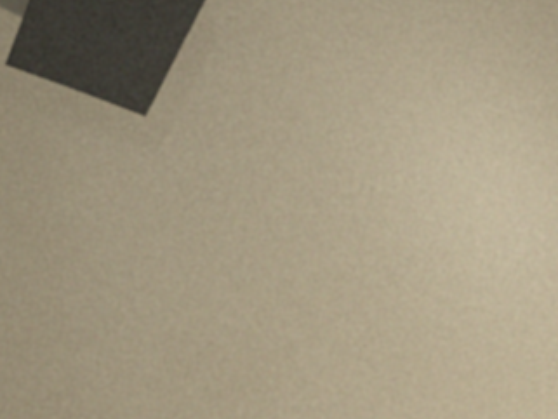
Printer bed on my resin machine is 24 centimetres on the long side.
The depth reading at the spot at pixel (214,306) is 50 centimetres.
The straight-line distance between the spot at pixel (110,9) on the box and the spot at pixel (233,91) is 13 centimetres.
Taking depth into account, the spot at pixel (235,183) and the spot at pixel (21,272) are 17 centimetres apart.
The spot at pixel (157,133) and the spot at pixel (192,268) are 12 centimetres apart.
